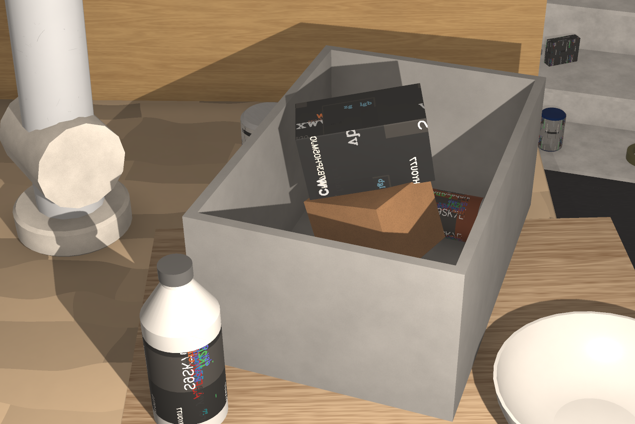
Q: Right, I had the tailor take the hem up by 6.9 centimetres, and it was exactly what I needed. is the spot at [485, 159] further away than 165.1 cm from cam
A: no
